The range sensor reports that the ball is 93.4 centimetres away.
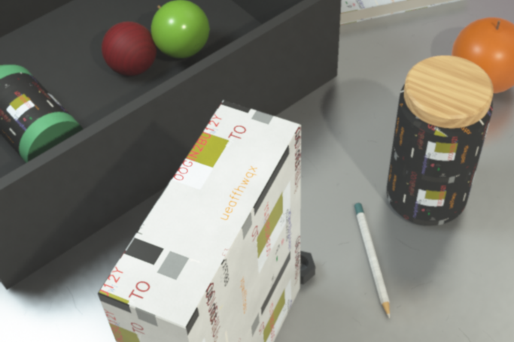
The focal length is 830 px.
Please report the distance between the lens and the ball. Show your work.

Depth ≈ 93.4 cm (from the question)
Answer: 93.4 cm
